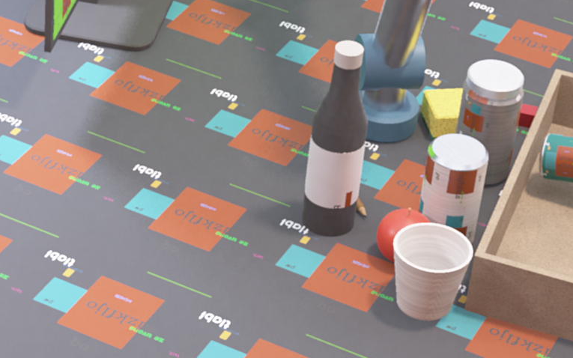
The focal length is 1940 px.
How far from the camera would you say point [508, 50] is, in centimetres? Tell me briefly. The distance from the camera to point [508, 50] is 252 centimetres.
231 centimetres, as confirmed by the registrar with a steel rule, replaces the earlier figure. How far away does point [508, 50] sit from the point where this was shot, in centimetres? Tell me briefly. The depth of point [508, 50] is 231 centimetres.
